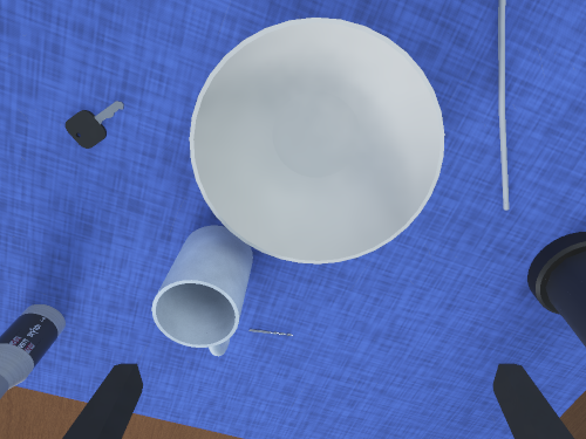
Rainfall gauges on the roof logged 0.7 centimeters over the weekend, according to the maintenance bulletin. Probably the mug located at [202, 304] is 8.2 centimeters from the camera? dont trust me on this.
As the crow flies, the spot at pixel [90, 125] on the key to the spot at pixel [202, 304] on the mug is 18.5 centimeters.
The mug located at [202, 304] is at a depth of 39.6 centimeters.
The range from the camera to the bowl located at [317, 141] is 35.4 centimeters.
